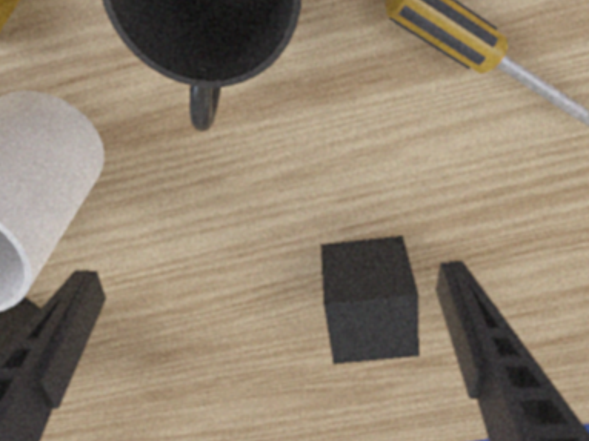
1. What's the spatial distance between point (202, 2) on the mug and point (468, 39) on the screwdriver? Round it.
I'd say 6 in.
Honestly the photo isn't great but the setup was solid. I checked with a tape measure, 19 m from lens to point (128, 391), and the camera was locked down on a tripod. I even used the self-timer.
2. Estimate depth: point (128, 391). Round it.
About 19 in, going by the photo. Is 19 m a typo?
